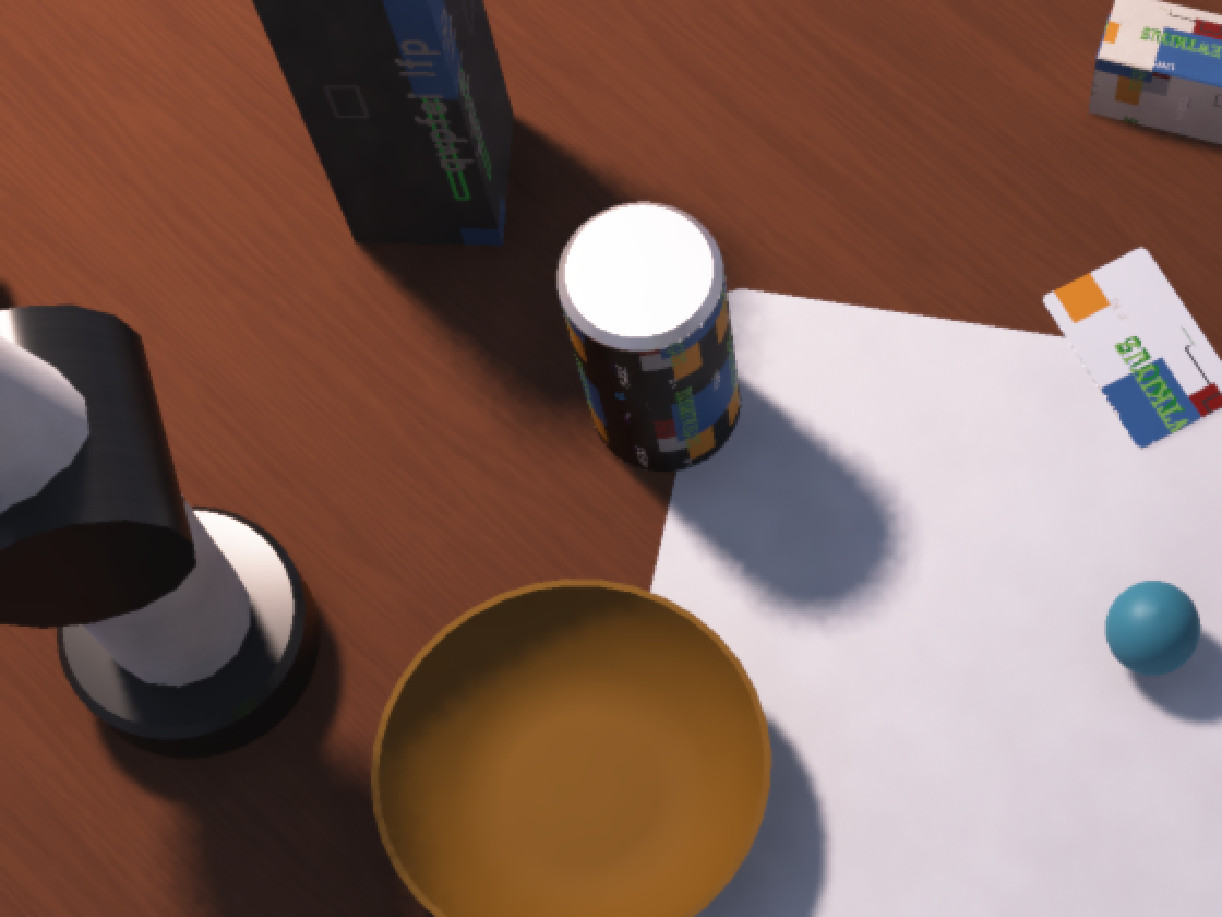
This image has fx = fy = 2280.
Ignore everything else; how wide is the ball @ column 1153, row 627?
3.9 centimeters.
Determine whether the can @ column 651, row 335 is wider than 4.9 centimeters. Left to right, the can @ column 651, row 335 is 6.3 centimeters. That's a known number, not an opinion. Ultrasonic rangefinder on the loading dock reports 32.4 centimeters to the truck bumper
Yes.
